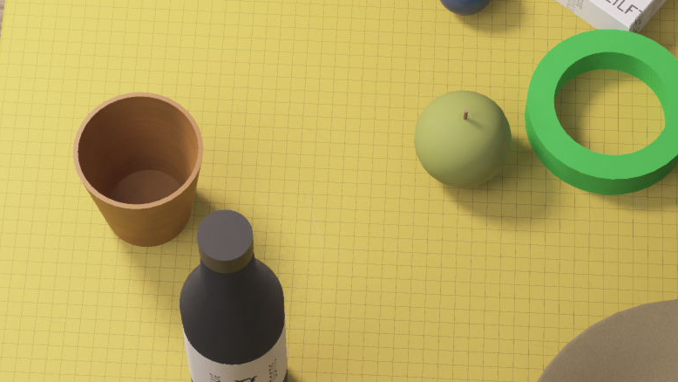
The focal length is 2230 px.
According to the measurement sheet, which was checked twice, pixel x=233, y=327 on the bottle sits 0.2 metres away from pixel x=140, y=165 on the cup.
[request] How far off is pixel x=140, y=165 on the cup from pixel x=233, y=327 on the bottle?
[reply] 0.2 metres
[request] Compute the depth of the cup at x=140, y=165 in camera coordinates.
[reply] 1.23 metres
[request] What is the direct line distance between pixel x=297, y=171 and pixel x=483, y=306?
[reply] 0.13 metres
